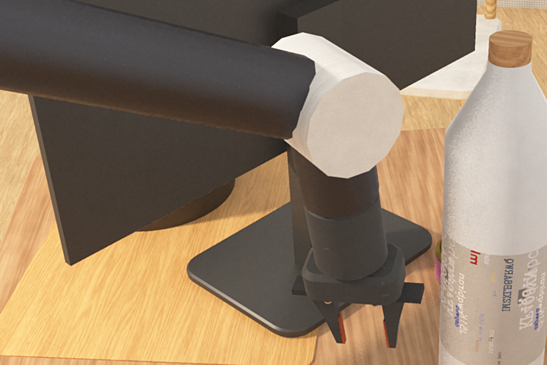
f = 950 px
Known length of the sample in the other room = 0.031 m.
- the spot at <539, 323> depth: 0.761 m
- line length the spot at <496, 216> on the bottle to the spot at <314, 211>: 0.158 m
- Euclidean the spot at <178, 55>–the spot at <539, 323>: 0.409 m
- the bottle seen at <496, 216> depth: 0.697 m
